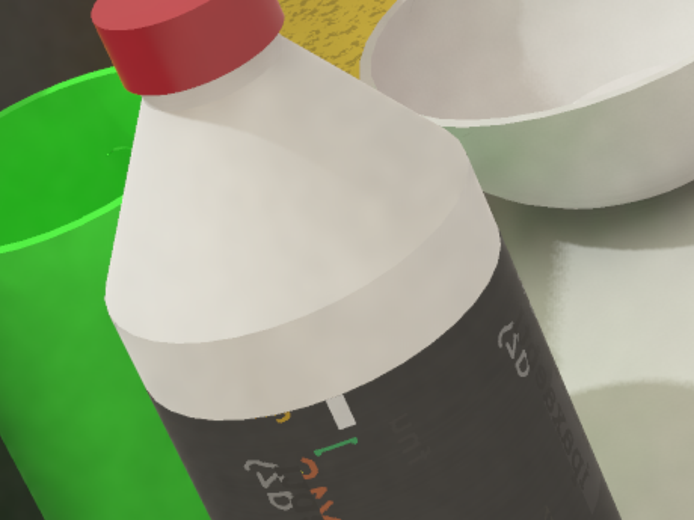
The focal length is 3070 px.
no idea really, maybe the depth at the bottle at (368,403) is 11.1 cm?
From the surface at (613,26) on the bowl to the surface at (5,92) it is 16.5 cm.
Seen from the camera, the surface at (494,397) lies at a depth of 53 cm.
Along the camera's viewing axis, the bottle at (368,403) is 51.8 cm out.
